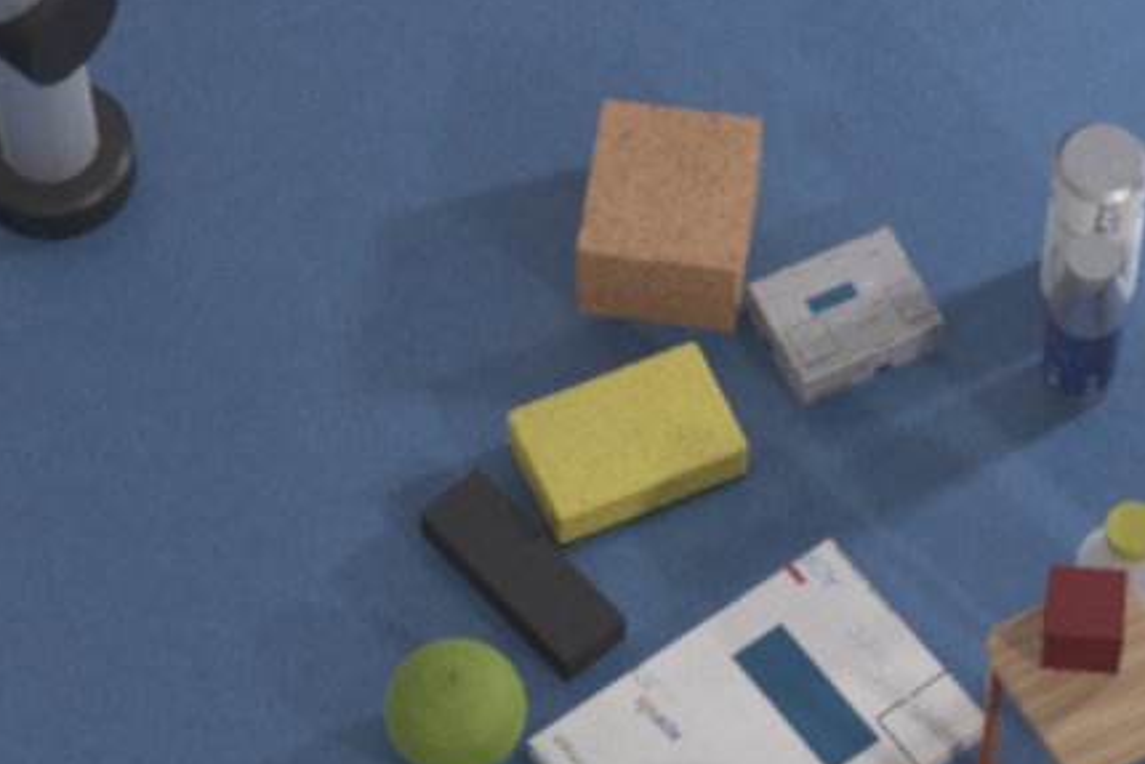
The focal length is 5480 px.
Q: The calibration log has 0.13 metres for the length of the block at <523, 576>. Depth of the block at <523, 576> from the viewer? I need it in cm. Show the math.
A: True size = 13.0 cm (as stated)
Edges: (442, 493), (602, 657)
Apparent size = sqrt((602 - 442)^2 + (657 - 493)^2) = 229 px
Distance from the camera = focal length * true size / apparent size = 5480 * 13.0 / 229 = 311.1 cm
